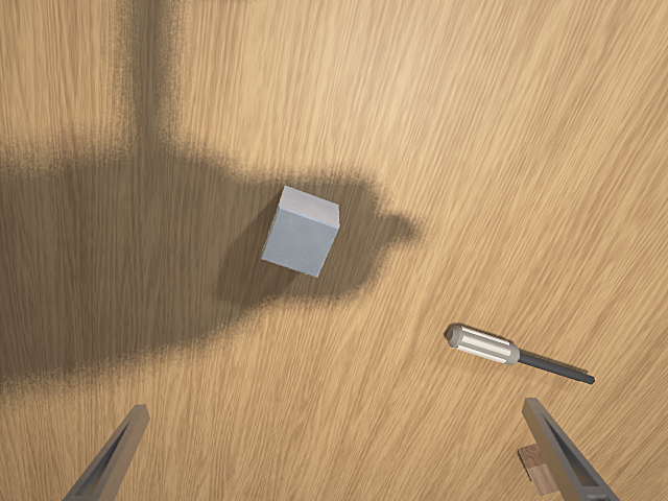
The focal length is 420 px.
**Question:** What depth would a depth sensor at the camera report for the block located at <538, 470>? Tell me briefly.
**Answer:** I'd say 31.9 cm.

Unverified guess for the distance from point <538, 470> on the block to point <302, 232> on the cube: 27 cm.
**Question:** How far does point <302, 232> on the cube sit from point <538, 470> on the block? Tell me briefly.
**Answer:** ~27.1 cm

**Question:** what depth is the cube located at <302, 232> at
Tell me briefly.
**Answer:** I'd estimate 20.9 cm.

